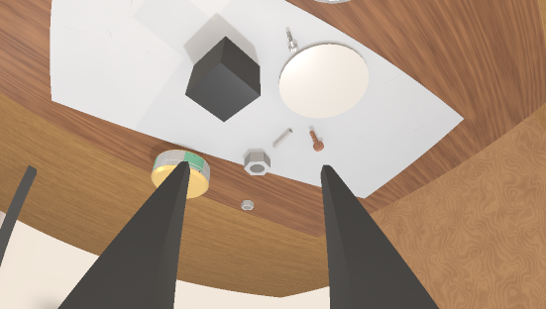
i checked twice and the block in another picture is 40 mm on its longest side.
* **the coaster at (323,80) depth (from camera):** 289 mm
